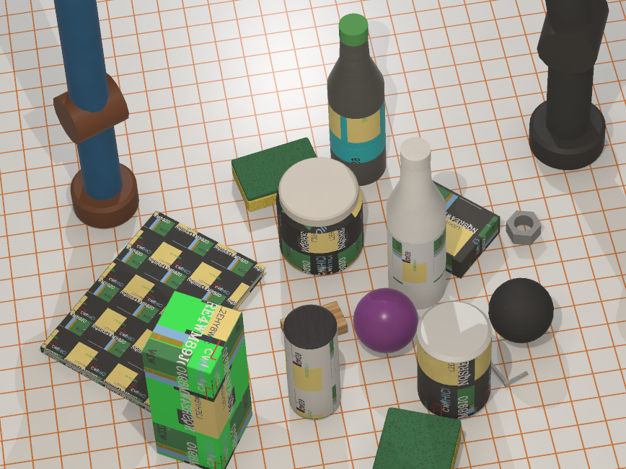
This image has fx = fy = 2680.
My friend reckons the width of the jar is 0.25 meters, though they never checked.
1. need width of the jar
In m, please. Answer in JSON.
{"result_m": 0.09}
